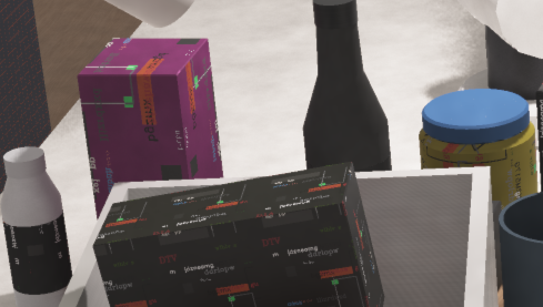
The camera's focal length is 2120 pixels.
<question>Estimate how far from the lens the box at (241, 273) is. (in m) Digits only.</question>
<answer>1.26</answer>
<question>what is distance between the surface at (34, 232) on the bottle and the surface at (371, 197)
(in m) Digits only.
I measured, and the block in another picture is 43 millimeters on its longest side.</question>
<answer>0.27</answer>
